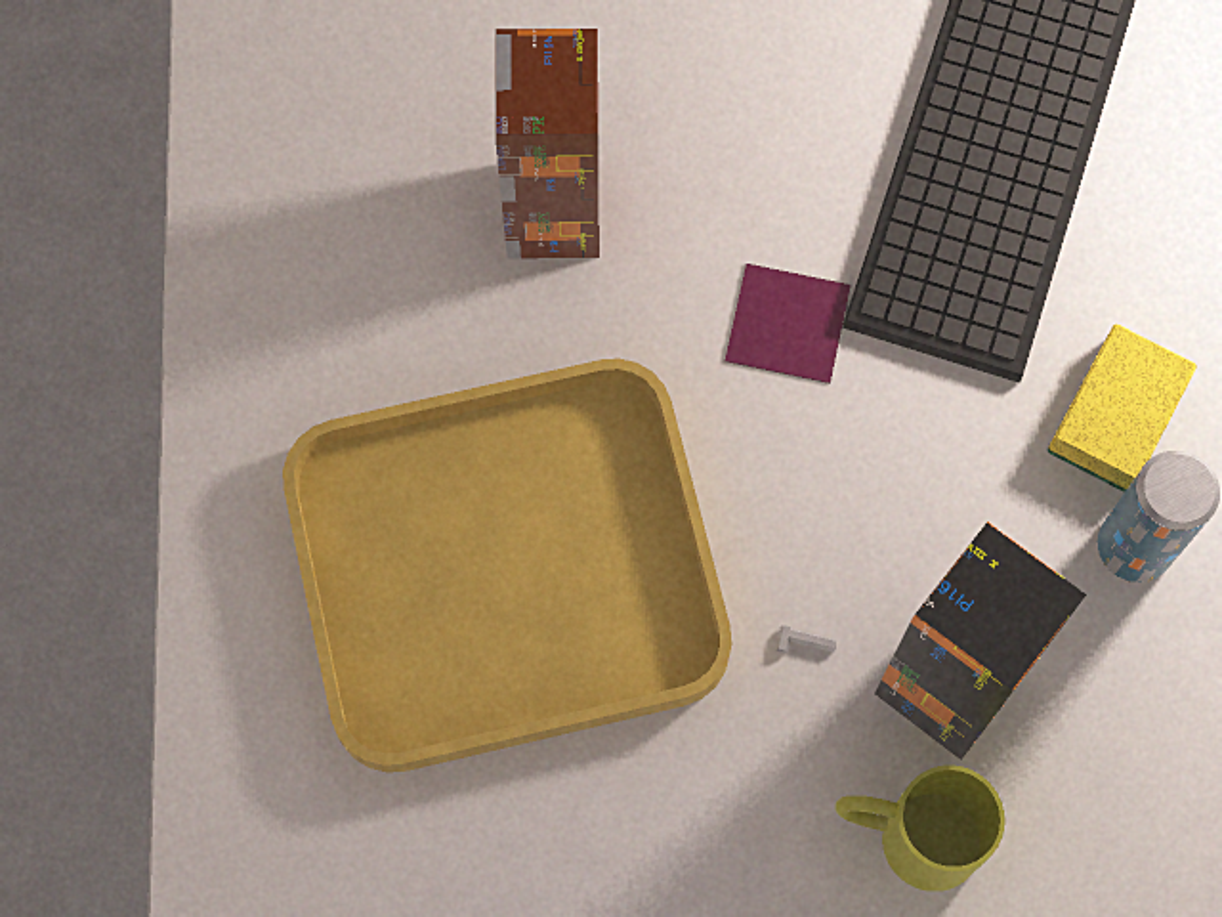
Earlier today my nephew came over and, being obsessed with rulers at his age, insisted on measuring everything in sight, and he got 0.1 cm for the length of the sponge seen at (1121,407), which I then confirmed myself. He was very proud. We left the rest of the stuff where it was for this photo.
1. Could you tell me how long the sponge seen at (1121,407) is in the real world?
I think there's been a mix-up: it looks like 0.1 metres, not 0.1 cm.
